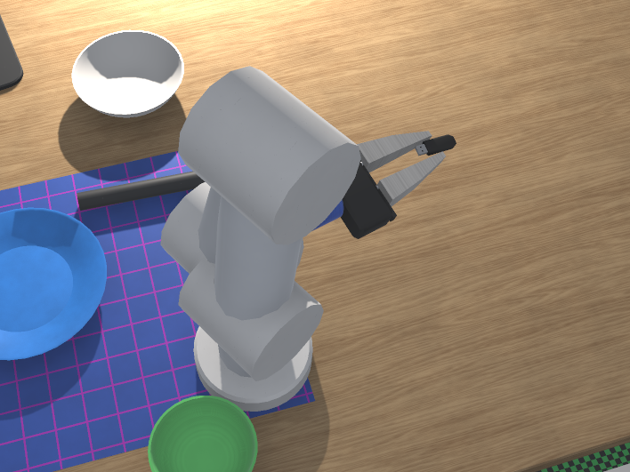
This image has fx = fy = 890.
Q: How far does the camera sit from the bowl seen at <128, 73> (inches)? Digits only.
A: 52.5
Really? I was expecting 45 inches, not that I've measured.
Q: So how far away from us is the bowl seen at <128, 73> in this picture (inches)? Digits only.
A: 52.5
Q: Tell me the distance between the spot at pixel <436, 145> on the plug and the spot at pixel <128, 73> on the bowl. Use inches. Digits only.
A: 20
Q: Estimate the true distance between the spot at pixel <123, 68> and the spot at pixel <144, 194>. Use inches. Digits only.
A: 9.7
